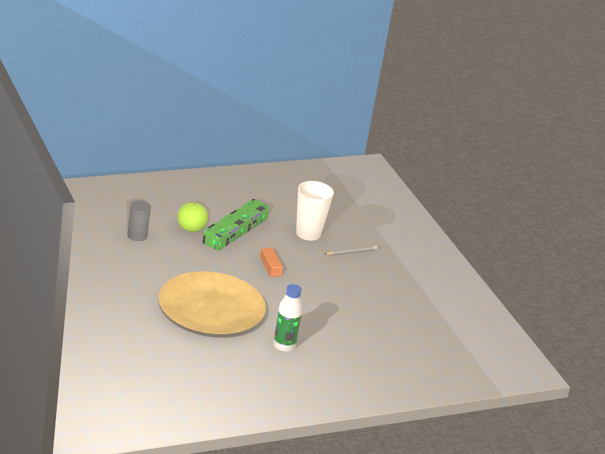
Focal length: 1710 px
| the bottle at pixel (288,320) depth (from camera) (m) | 3.39 |
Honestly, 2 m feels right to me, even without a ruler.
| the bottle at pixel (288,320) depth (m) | 3.39 |
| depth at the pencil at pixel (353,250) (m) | 3.77 |
